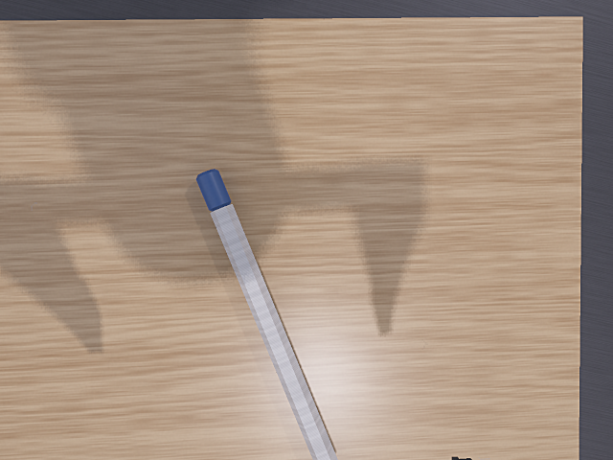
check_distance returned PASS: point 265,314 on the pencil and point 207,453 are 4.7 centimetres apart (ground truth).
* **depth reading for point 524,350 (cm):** 14.2
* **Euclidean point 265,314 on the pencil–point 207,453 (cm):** 4.7
